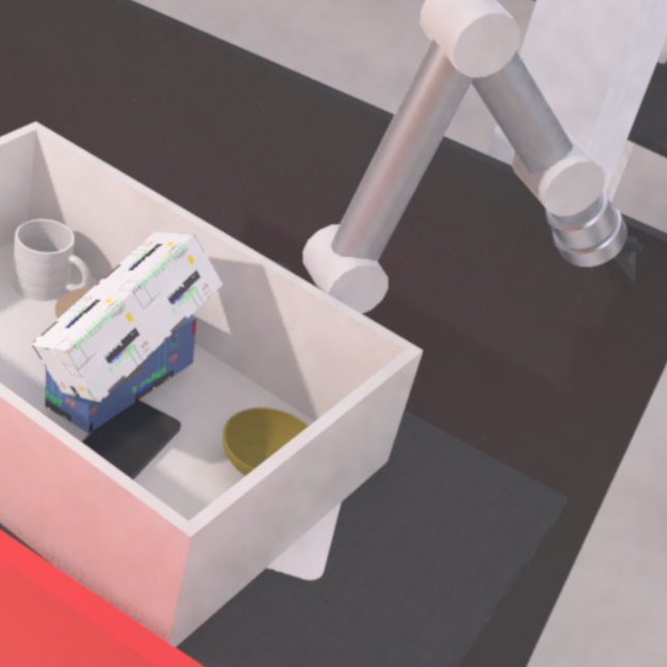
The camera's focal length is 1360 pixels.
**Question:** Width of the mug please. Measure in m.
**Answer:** 0.09

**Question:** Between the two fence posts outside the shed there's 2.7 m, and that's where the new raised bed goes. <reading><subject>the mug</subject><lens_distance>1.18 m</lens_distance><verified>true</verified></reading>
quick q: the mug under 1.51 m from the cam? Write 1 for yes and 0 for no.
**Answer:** 1

